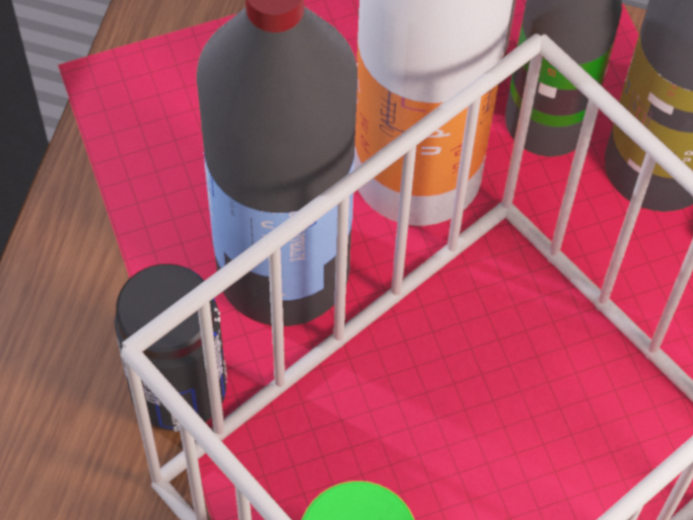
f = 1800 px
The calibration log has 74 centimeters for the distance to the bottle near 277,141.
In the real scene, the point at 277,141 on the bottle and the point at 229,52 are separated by 4.1 centimeters, point to point.
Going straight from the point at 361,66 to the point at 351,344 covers 14.5 centimeters.
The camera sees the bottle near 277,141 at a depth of 74 centimeters.
